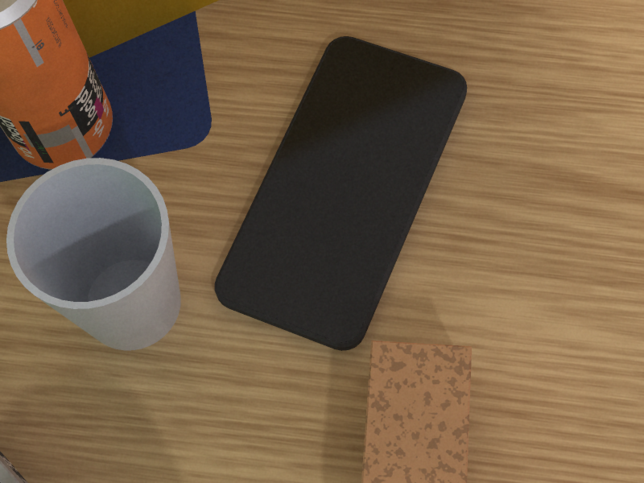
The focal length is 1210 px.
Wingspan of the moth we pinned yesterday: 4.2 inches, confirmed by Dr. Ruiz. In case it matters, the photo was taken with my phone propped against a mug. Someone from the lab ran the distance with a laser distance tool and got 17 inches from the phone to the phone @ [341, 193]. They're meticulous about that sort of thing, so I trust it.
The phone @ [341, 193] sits 17 inches from the camera.
